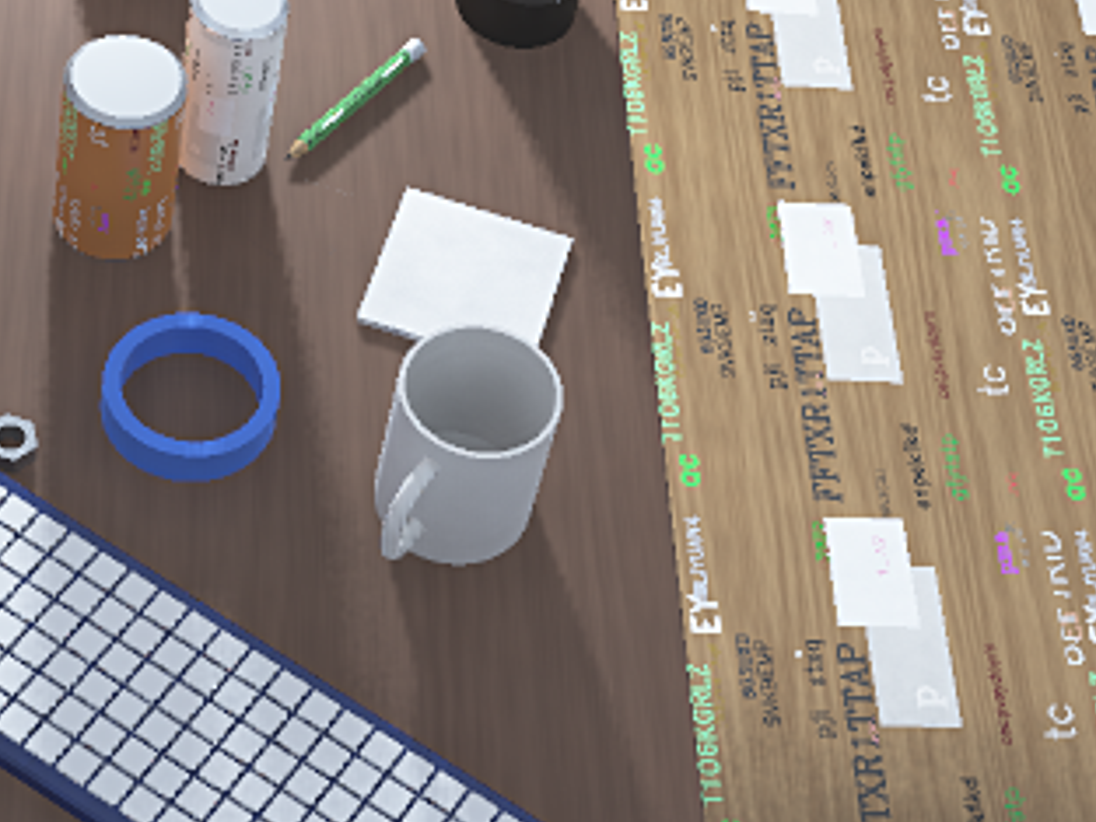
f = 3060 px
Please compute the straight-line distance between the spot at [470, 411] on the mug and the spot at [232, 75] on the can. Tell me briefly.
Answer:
My estimate is 0.7 ft.
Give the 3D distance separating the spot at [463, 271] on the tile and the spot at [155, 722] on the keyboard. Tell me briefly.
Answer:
Roughly 1.1 ft in a straight line.
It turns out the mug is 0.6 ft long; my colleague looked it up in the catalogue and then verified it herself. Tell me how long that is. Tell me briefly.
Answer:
From what you told me, 0.6 ft.
